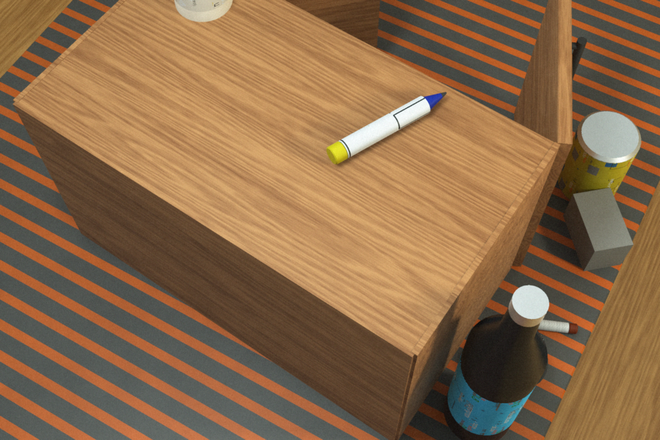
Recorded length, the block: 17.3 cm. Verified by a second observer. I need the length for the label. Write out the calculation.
Actual span ≈ 17.3 cm (given)
So the length is 17.3 cm.
